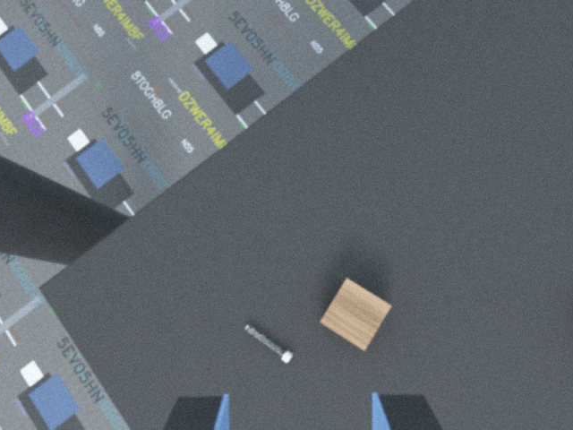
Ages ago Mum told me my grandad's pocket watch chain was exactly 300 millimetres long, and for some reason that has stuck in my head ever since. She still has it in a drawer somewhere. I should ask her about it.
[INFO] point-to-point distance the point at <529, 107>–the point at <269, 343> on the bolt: 259 millimetres
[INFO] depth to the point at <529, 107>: 408 millimetres
